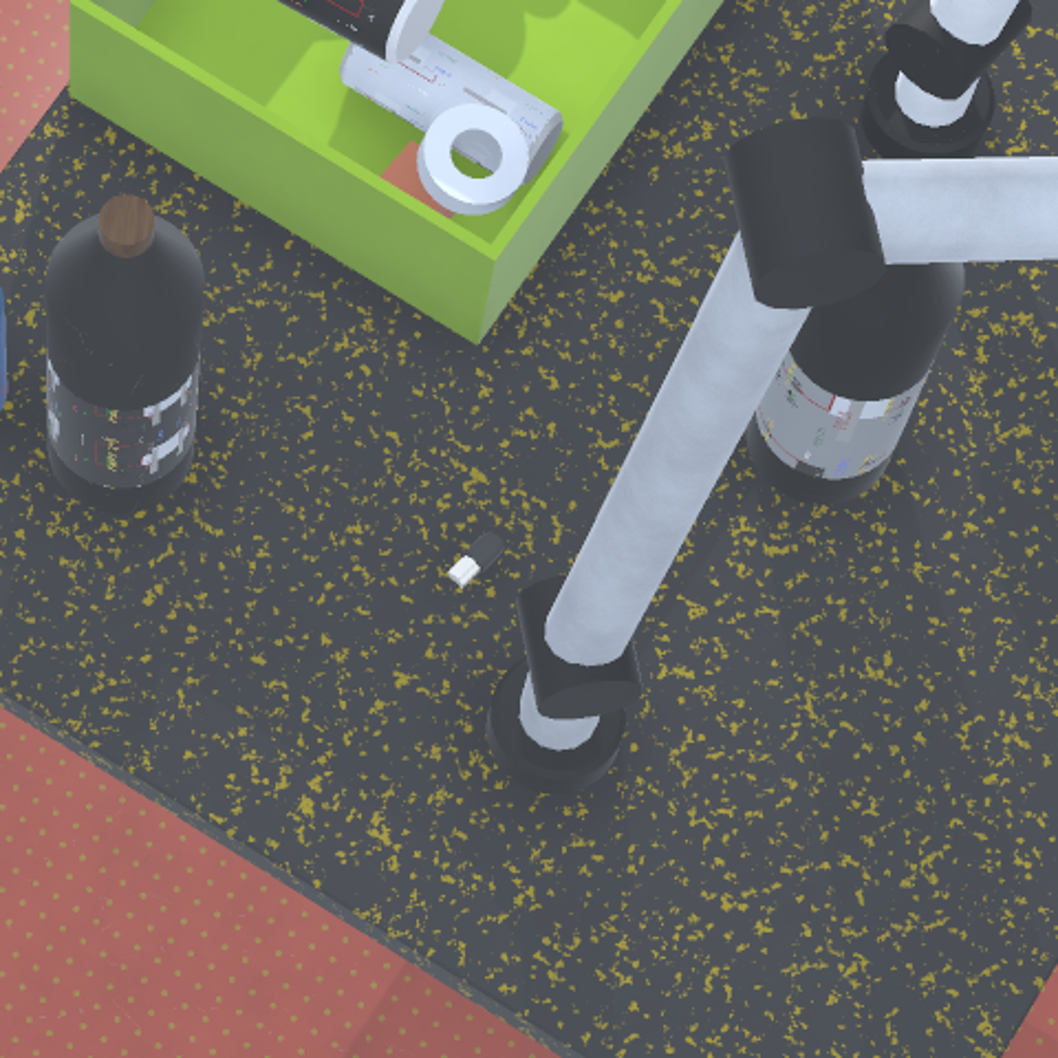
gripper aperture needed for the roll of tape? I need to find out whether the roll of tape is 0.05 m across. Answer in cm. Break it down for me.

Distance from the camera ≈ 263.7 cm
Opposite edges: (428, 130), (516, 188)
Size in pixels = √((516 − 428)² + (188 − 130)²) = 105 px
Focal length ≈ 4400 px
Physical size = distance from the camera × size in pixels ÷ focal length = 263.7 × 105 ÷ 4400 = 6.3 cm
